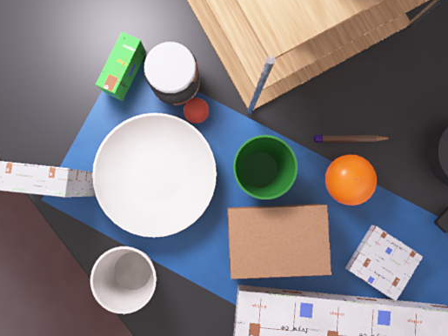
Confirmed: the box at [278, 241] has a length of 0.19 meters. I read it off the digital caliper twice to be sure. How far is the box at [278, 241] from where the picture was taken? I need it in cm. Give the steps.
True size = 19.0 cm (given)
Edge pixels: (229, 243), (329, 239)
Size in pixels = sqrt((329 - 229)**2 + (243 - 239)**2) = 100 px
Focal length ~ 580 px
Distance = focal length * true size / size in pixels = 580 * 19.0 / 100 = 110.2 cm
